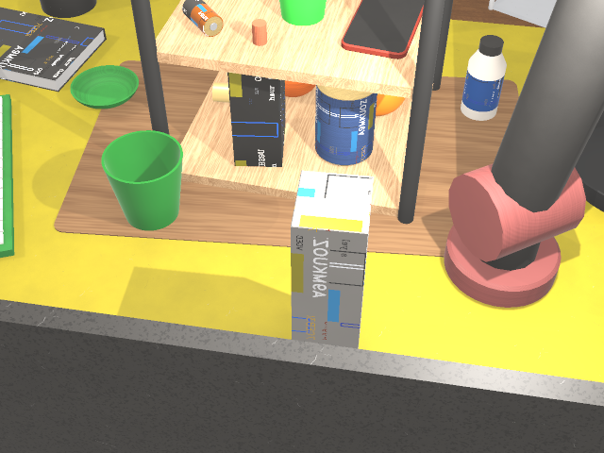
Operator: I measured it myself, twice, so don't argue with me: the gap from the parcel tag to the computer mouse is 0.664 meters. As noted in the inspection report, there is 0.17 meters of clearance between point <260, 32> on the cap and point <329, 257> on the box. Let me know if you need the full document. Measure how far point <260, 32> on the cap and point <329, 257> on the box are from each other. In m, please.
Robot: 0.17 meters
